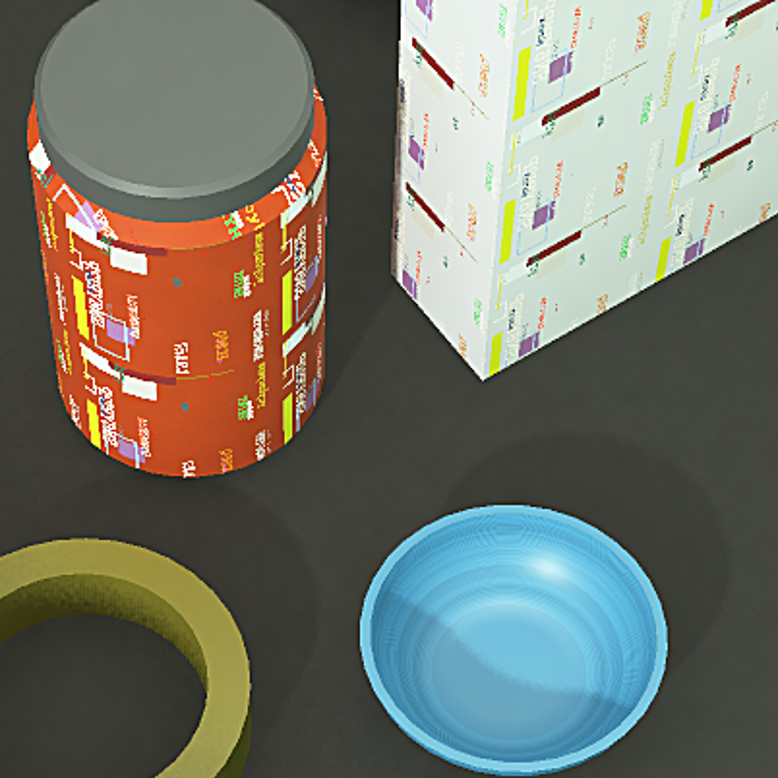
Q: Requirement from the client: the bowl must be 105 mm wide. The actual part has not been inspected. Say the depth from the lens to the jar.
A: The z-distance from the camera to the jar is 801 mm.
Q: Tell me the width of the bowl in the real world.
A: The true width of the bowl is 90 mm.
